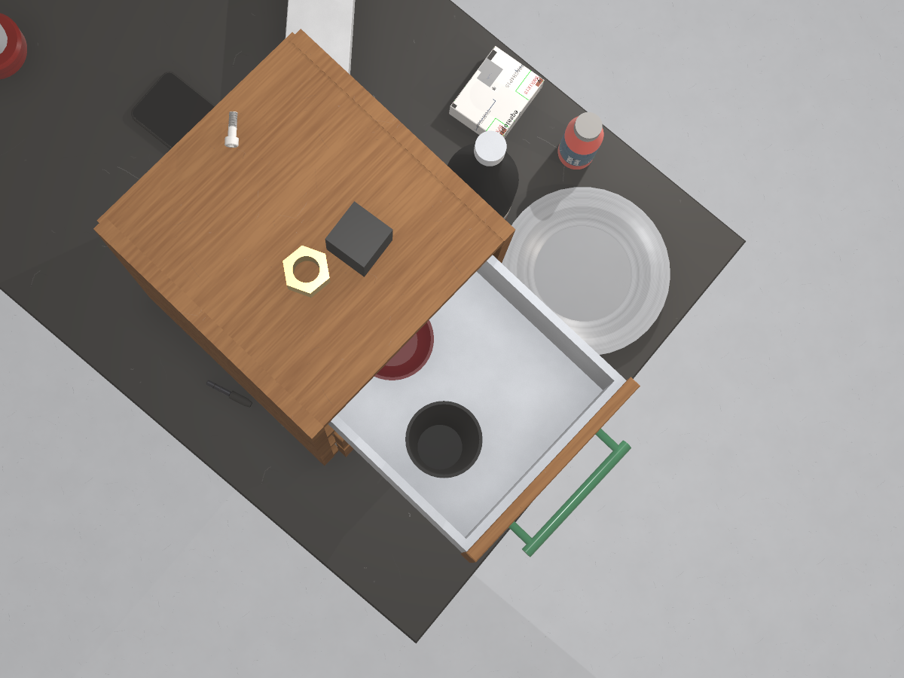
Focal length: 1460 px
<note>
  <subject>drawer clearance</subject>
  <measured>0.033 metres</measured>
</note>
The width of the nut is 0.04 metres.
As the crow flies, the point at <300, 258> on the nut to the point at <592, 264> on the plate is 0.48 metres.
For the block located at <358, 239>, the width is 0.05 metres.
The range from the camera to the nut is 1.3 metres.
